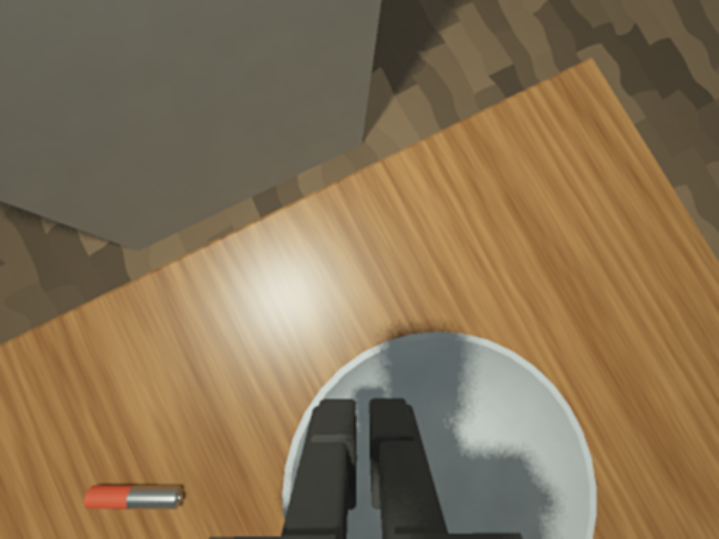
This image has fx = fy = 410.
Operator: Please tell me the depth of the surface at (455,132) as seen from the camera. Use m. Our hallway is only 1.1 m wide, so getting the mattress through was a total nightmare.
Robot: The camera depth at the surface at (455,132) is 0.249 m.
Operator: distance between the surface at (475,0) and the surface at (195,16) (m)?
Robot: Going straight from the surface at (475,0) to the surface at (195,16) covers 0.83 m.
